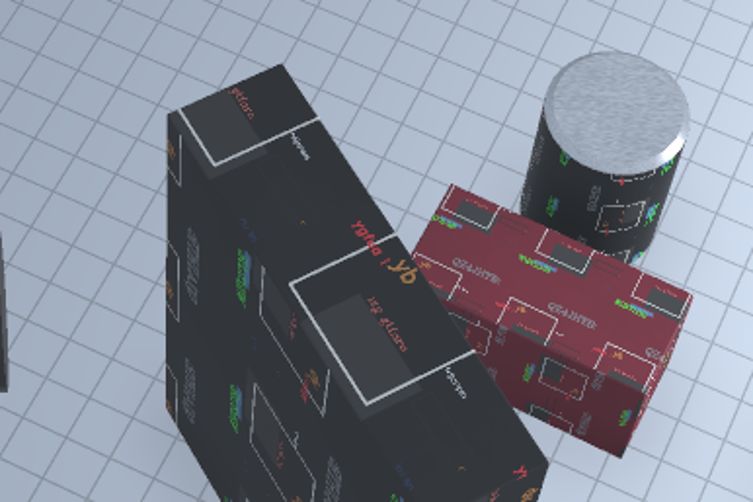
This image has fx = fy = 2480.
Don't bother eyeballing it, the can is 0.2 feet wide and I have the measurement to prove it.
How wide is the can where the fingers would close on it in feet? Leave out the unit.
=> 0.2
